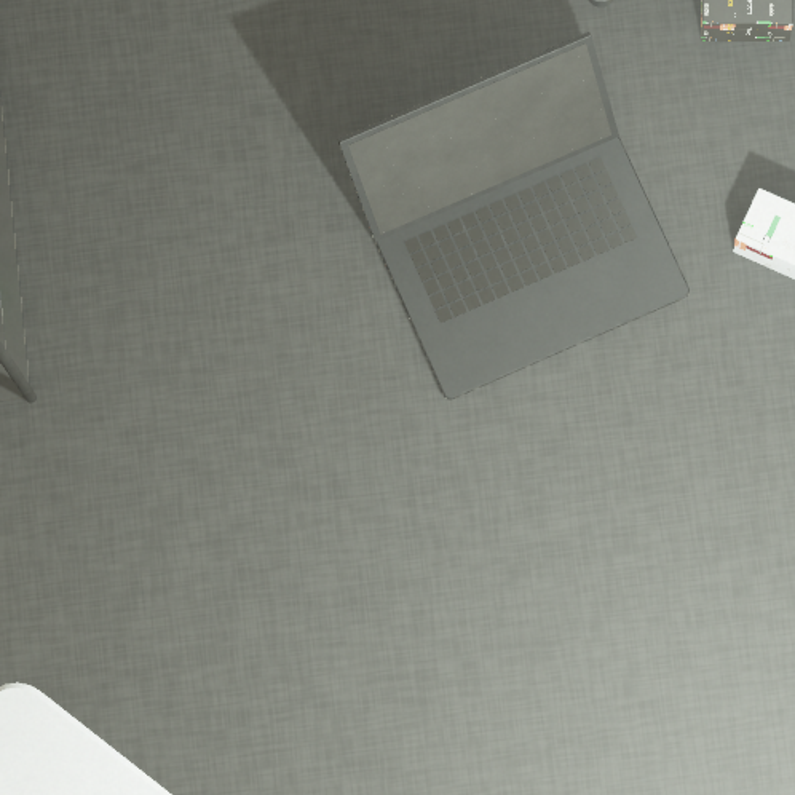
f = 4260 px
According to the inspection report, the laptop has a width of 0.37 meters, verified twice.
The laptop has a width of 0.37 meters.
